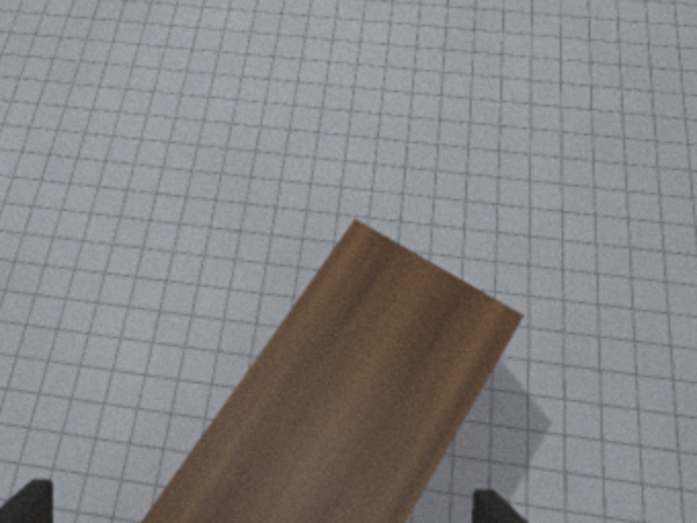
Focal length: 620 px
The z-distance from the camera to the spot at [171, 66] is 7 inches.
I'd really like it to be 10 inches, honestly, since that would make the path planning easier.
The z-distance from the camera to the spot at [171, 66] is 7 inches.
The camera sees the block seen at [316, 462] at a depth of 5 inches.
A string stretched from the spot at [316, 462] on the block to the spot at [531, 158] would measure 4 inches.
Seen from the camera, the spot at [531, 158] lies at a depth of 7 inches.
